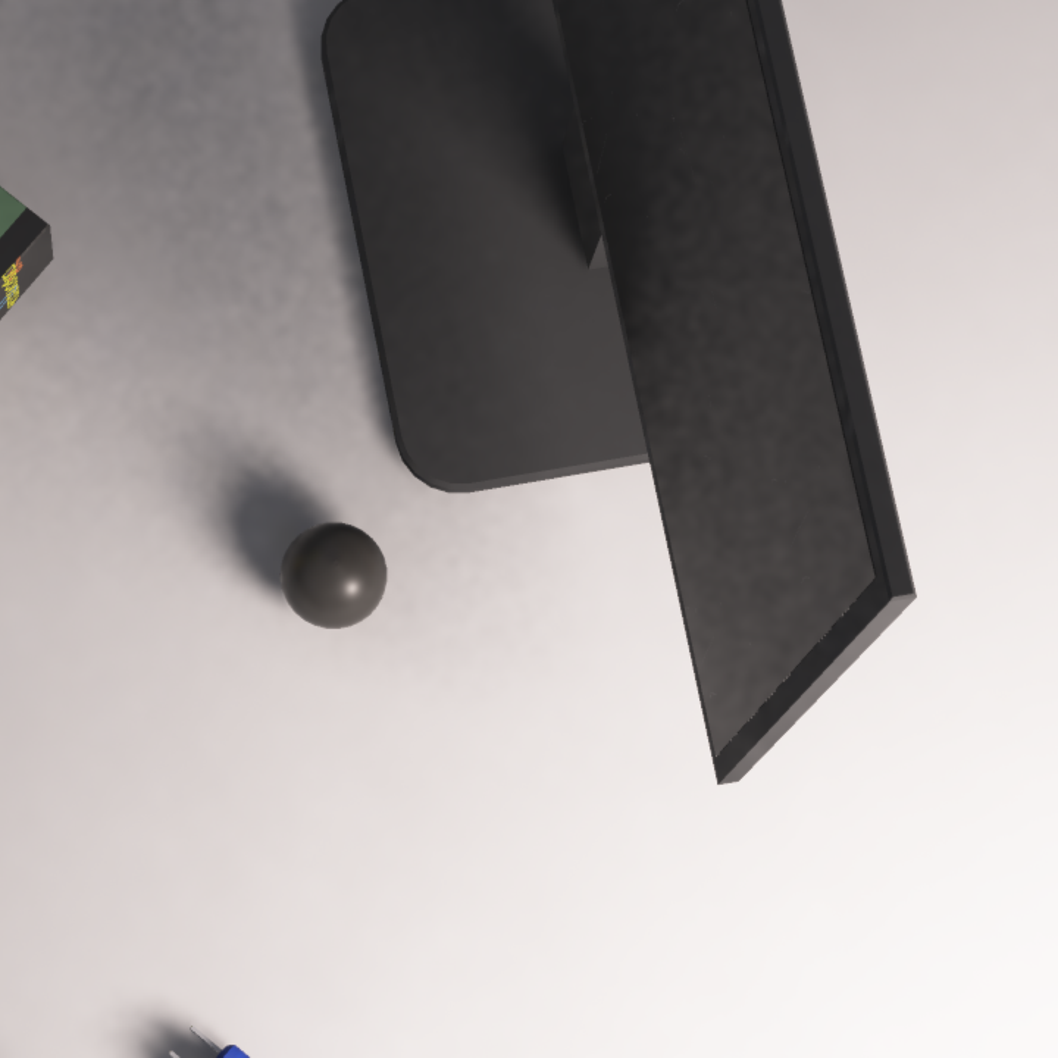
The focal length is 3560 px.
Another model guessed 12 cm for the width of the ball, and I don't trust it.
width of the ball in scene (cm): 4
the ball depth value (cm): 140
